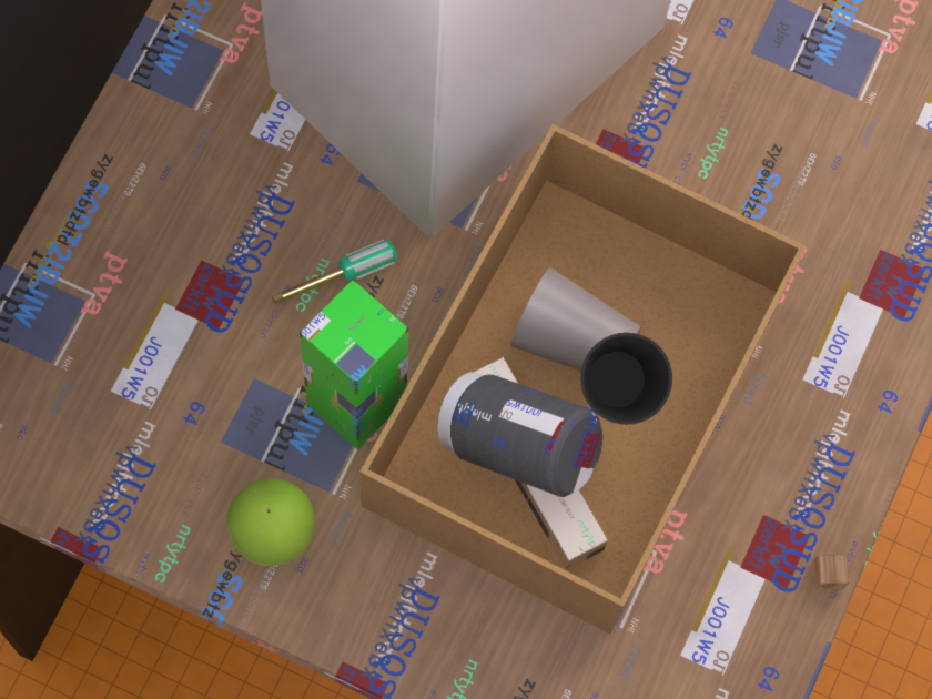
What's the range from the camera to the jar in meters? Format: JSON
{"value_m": 1.97}
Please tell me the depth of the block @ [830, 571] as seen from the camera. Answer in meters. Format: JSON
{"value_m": 2.06}
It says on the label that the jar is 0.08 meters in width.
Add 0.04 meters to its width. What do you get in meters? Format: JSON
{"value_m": 0.12}
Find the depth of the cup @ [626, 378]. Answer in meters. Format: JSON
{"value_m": 2.07}
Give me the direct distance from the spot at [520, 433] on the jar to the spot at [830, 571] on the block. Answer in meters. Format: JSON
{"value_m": 0.33}
